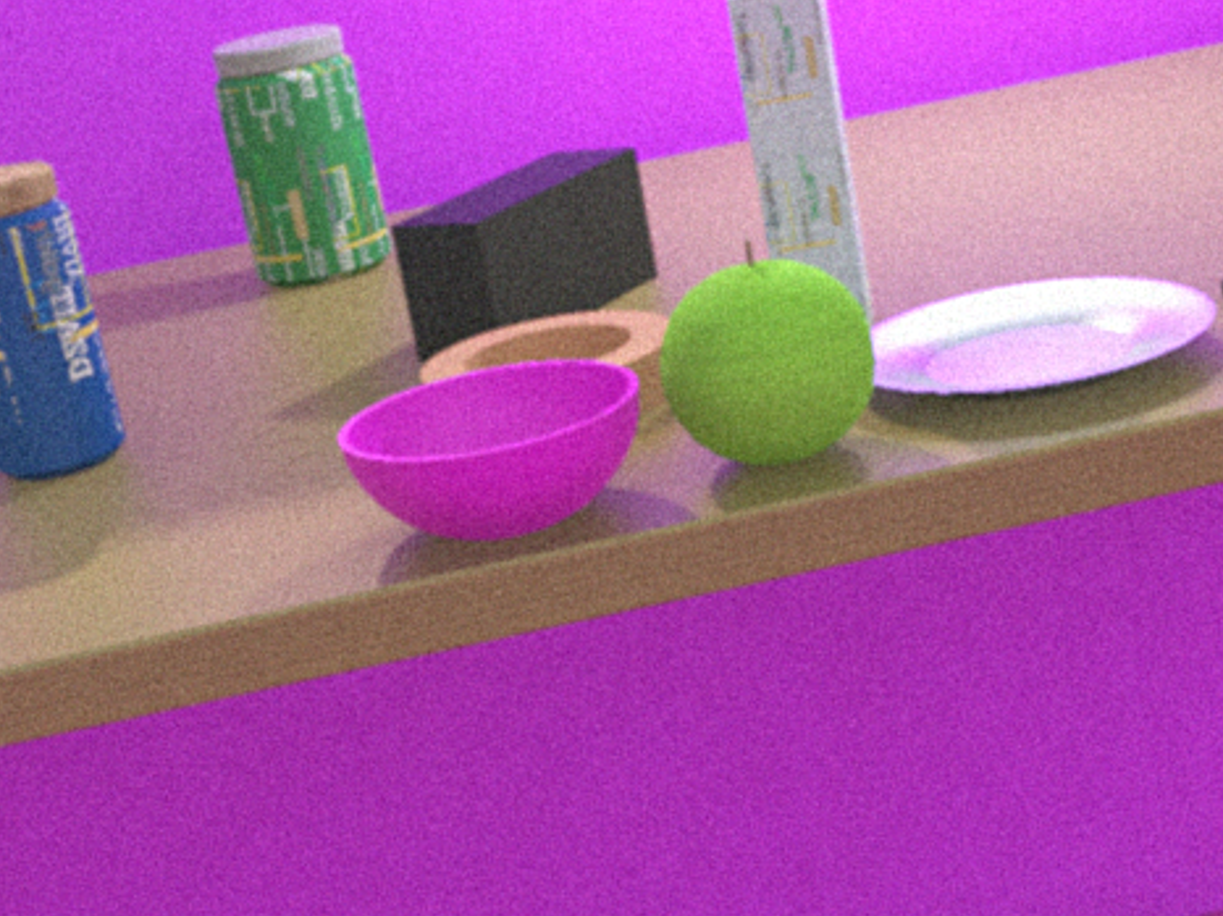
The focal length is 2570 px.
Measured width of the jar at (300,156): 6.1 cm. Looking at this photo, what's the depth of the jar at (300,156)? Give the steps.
True size = 6.1 cm (given)
Opposite edges: (234, 172), (368, 142)
Size in pixels = √((368 - 234)² + (172 - 142)²) = 137 px
Distance from the camera = focal length · true size / size in pixels = 2570 · 6.1 / 137 = 114.4 cm
